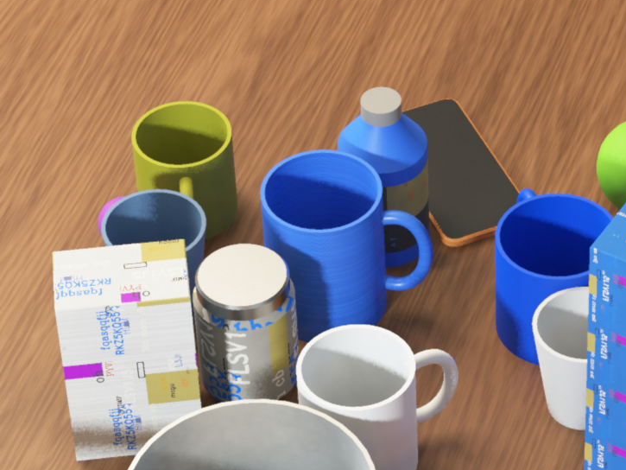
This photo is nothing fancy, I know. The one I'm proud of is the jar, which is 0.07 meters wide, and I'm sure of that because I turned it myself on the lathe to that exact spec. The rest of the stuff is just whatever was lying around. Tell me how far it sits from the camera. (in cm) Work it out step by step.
Physical size ≈ 7.0 cm (given)
Edges: (195, 326), (296, 319)
Size in pixels = sqrt((296 - 195)^2 + (326 - 319)^2) = 101 px
Focal length ≈ 3000 px
Depth = focal length * physical size / size in pixels = 3000 * 7.0 / 101 = 207.9 cm
